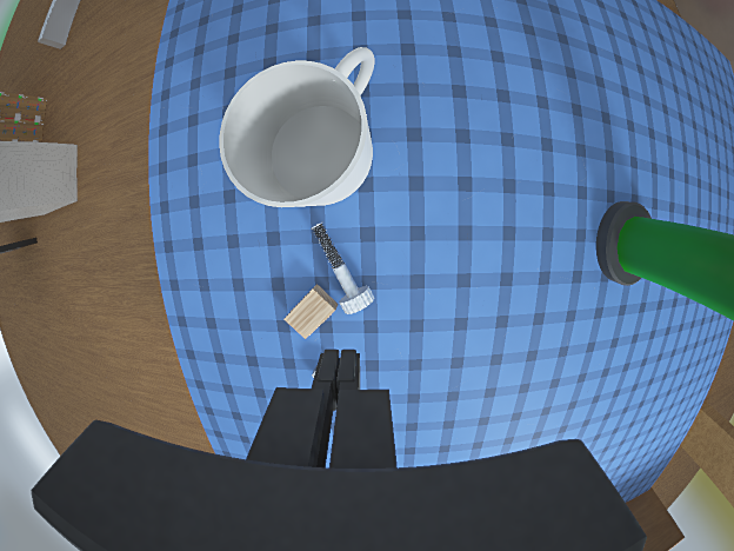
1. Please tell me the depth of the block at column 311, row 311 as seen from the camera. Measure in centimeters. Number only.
25.2
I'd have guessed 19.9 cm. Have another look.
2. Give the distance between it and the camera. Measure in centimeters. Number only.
25.2
